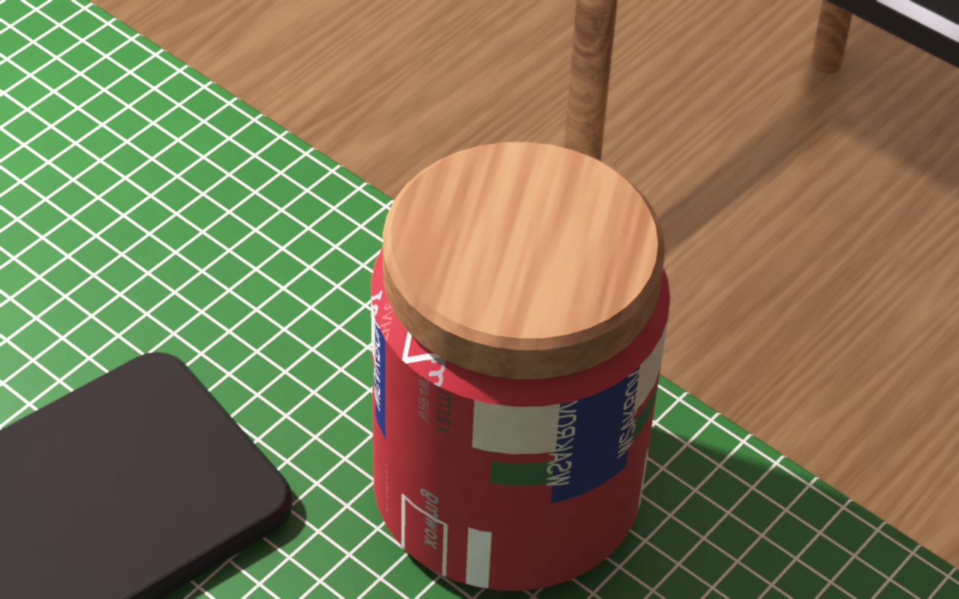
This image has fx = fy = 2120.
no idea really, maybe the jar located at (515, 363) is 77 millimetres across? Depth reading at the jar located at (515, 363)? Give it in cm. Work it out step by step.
True size ≈ 7.4 cm
Edges: (372, 366), (660, 366)
Apparent size = 660 - 372 = 288 px
Depth = focal length × true size / apparent size = 2120 × 7.4 / 288 = 54.5 cm
